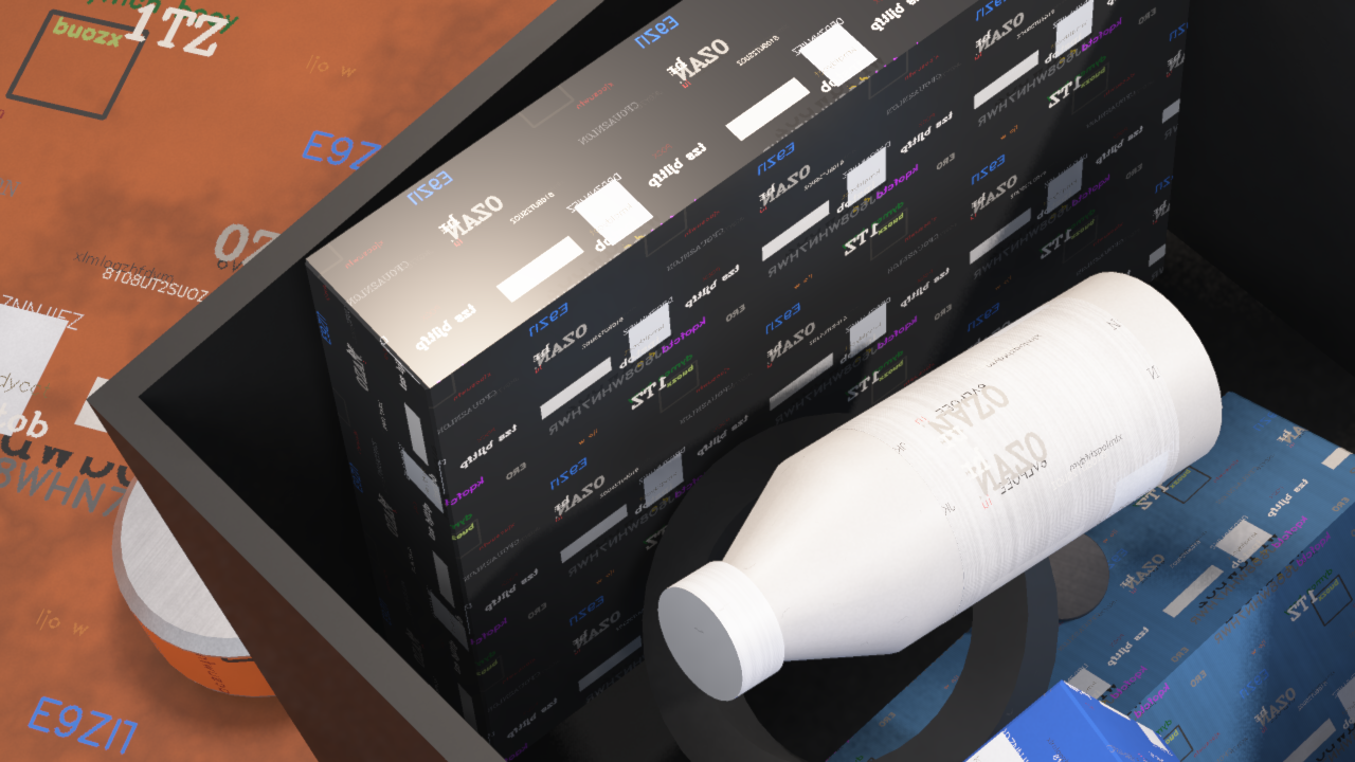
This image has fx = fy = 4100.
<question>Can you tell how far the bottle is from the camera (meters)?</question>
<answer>The depth is 0.961 metres.</answer>
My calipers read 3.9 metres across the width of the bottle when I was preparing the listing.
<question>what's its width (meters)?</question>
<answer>About 0.052 metres, going by the photo. Is 3.9 metres a typo?</answer>
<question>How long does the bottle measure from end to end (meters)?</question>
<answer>My estimate is 0.153 metres.</answer>
